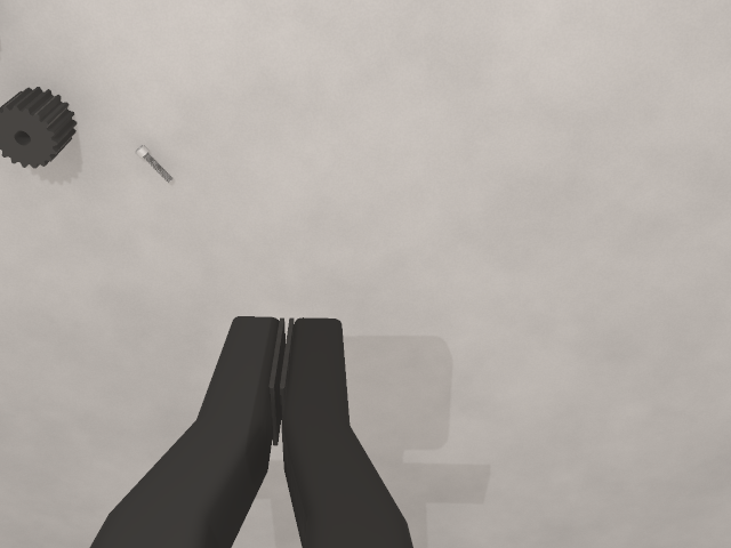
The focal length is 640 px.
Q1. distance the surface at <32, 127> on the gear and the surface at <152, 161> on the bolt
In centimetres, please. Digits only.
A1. 4.4

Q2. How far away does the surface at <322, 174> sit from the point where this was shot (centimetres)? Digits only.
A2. 25.9

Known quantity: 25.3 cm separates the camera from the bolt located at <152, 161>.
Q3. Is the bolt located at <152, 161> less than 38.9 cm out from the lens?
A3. Yep.

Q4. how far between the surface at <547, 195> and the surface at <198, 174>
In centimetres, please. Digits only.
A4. 14.2

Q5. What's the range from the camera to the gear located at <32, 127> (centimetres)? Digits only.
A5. 22.8

